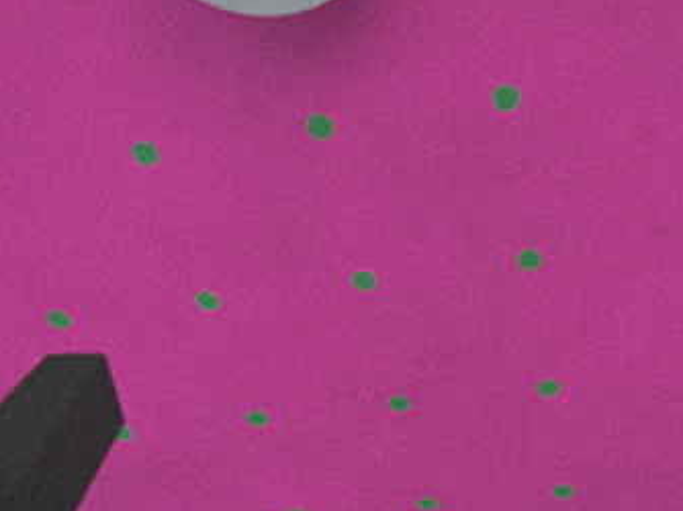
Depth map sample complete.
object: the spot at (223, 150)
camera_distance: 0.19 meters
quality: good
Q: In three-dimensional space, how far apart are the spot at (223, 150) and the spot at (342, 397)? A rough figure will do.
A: It comes to 0.09 meters.
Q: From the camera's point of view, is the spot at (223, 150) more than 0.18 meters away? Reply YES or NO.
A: YES
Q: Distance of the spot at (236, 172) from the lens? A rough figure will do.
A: It's 0.19 meters away.
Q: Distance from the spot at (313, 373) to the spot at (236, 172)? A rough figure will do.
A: 0.07 meters
